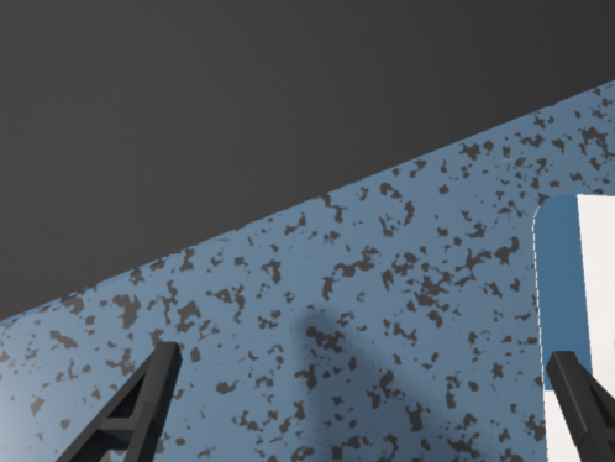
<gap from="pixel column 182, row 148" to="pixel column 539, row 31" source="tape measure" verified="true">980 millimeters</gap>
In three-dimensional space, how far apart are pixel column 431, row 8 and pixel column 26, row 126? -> Roughly 1044 millimeters.
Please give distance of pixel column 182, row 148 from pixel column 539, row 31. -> 980 millimeters.
